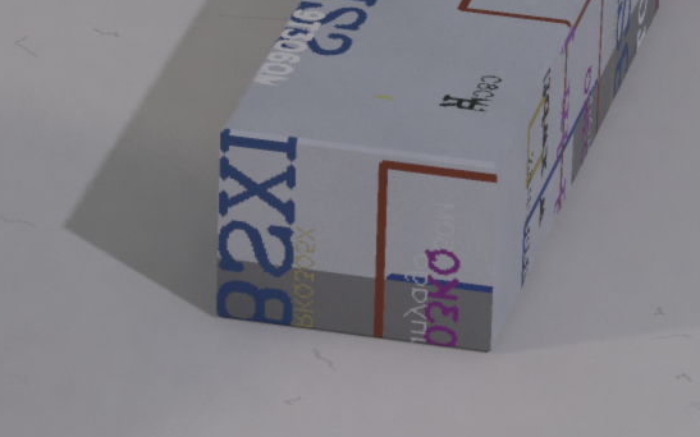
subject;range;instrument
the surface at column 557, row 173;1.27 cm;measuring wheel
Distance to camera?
I think there's been a mix-up: it looks like 1.27 m, not 1.27 cm.
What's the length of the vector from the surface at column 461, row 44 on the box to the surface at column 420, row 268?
0.05 m
